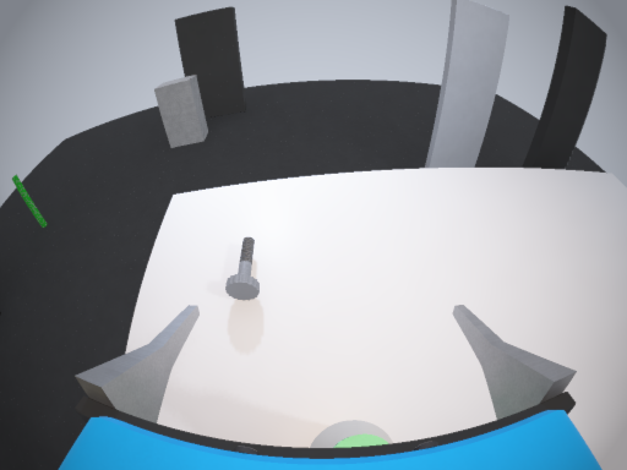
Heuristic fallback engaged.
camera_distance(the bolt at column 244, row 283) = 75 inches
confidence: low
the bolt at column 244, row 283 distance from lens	10.8 inches
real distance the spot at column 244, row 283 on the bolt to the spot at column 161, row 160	94.1 inches
